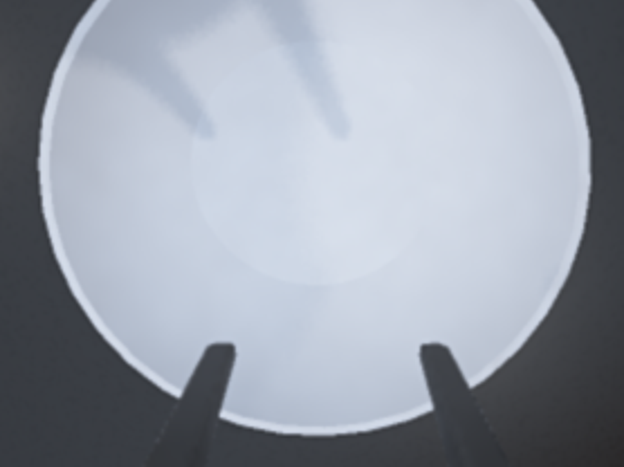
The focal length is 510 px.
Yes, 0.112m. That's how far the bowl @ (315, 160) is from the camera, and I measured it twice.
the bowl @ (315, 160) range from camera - 0.112m.
